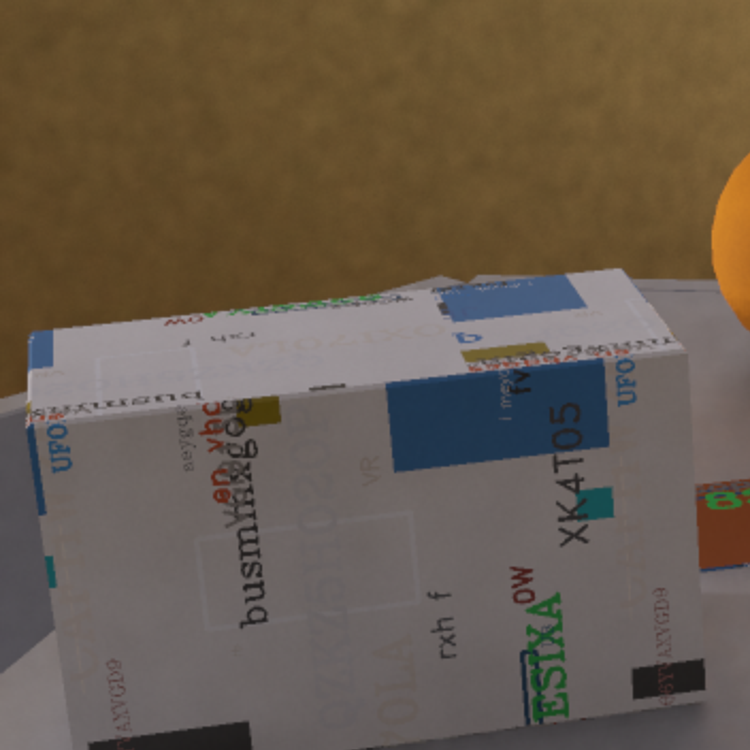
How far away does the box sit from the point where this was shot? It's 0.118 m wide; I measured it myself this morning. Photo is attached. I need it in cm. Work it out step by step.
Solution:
True size: about 11.8 cm (your figure)
Endpoints: (46, 562), (692, 474)
Size in pixels = sqrt((692 - 46)^2 + (562 - 474)^2) = 652 px
Focal length: about 2660 px
Distance from the camera = focal length * true size / size in pixels = 2660 * 11.8 / 652 = 48.1 cm
